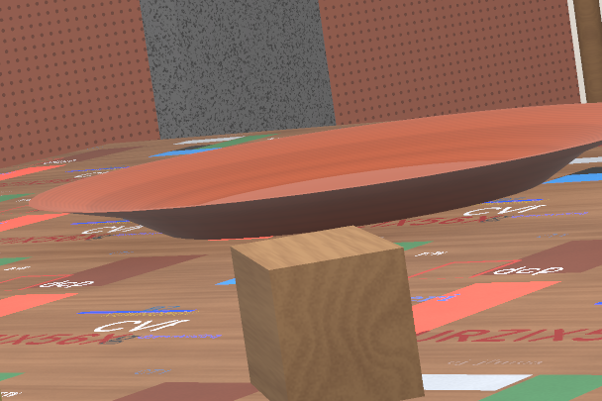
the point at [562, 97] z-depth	5211 millimeters.
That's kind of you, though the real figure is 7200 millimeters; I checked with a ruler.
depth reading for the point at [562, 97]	7200 millimeters.
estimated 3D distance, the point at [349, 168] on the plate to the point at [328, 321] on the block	615 millimeters.
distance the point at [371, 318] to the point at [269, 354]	36 millimeters.
